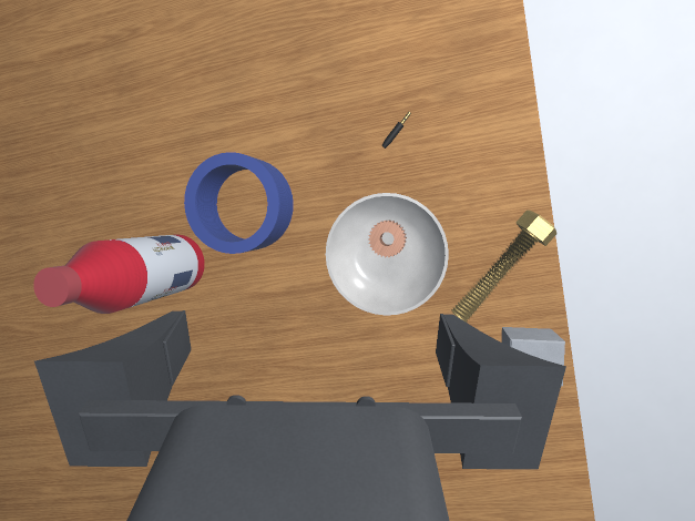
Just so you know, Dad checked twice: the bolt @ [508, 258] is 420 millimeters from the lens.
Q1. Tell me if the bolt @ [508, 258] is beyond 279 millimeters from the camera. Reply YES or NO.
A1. YES

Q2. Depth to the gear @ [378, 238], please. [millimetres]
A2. 432 millimeters

